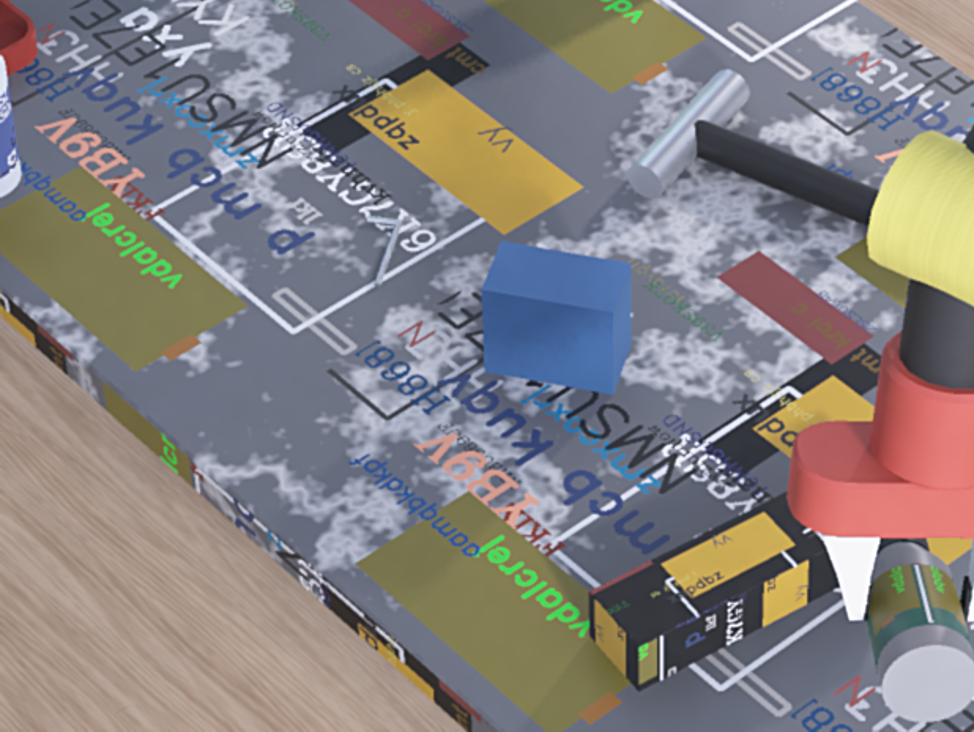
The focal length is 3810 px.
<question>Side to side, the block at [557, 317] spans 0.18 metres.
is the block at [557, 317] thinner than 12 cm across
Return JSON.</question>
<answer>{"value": false}</answer>
